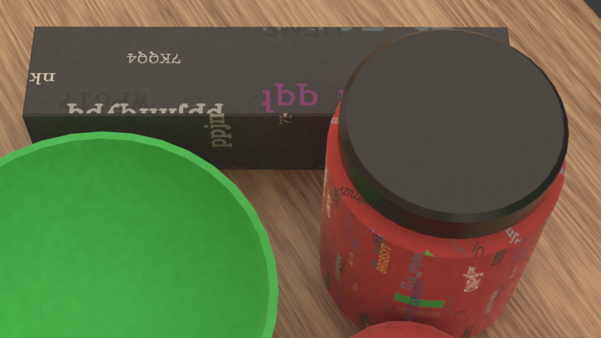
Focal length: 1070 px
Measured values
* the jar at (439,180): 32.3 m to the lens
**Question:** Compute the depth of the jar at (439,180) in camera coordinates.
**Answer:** That 32.3 m doesn't fit this picture. I'd estimate 32.3 centimetres.

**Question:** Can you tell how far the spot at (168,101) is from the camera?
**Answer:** 41 centimetres

